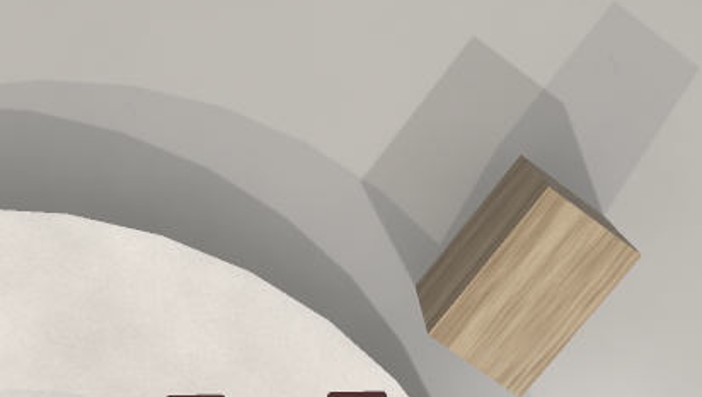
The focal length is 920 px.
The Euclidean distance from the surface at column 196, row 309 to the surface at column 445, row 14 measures 96 mm.
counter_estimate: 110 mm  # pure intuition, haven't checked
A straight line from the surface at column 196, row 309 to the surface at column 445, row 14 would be 96 mm long.
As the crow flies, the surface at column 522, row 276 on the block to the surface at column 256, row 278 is 63 mm.
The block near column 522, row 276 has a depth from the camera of 218 mm.
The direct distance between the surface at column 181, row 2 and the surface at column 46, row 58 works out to 37 mm.
